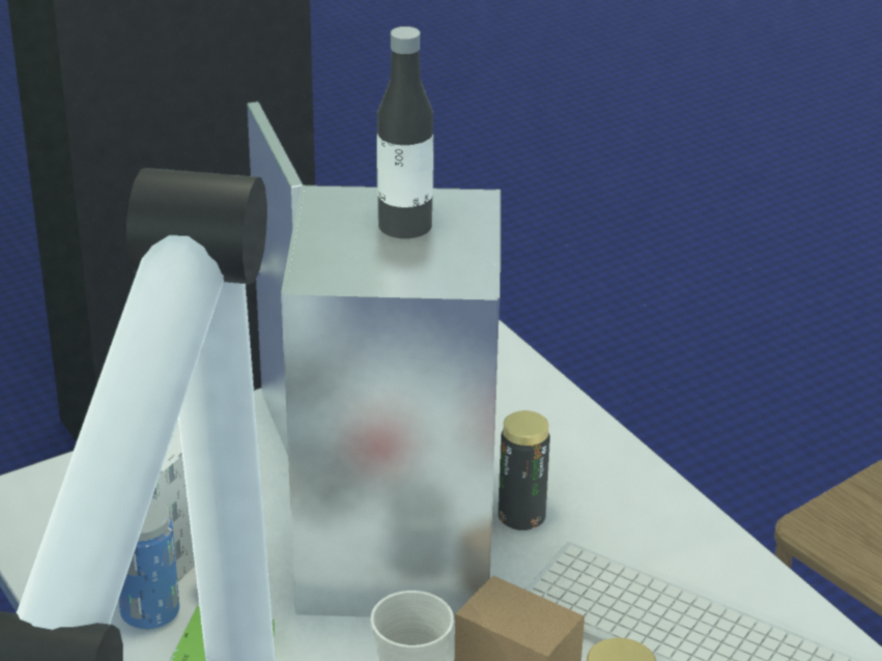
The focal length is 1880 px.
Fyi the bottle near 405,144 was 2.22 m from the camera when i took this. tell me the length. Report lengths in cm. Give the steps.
Distance from the camera ≈ 222.0 cm (given)
Edges: (405, 27), (405, 238)
Size in the image = 238 − 27 = 211 px
Real size = distance from the camera × size in the image / focal length = 222.0 × 211 / 1880 = 24.9 cm
